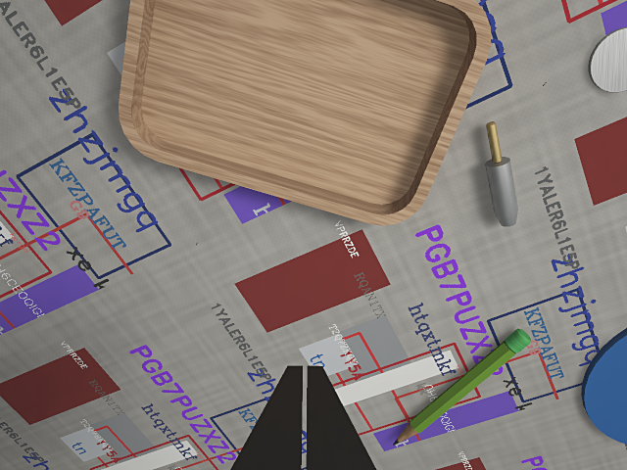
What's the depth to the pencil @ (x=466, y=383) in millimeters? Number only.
269
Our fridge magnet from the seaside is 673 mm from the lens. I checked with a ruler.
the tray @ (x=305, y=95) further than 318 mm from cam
no
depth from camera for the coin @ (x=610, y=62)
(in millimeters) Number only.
198
